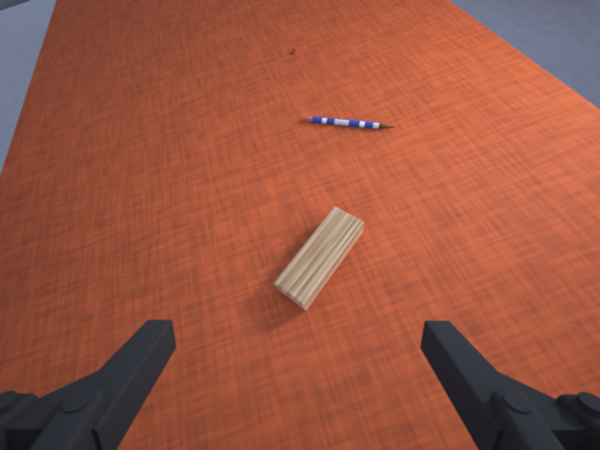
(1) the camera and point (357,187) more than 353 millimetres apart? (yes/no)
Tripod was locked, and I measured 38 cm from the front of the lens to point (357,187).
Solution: Yes.
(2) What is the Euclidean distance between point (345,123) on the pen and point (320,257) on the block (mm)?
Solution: Straight line: 232 millimetres.
